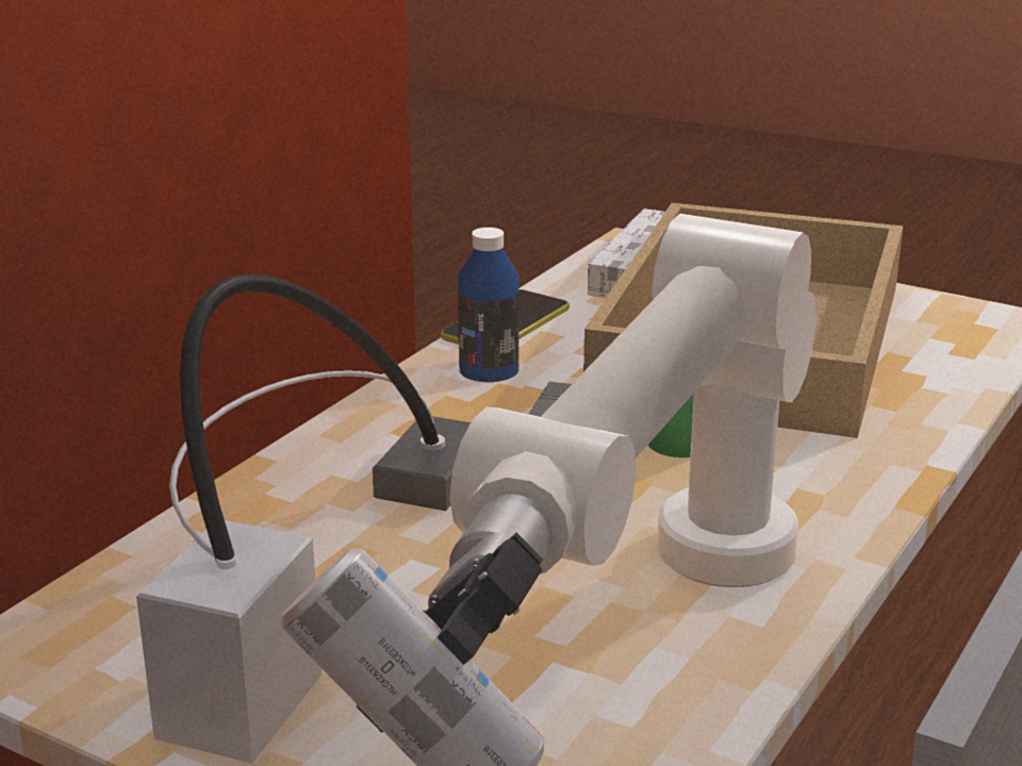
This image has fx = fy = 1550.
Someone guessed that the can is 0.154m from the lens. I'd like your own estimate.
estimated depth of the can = 0.718m
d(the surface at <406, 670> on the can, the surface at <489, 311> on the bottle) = 0.8m
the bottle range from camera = 1.492m
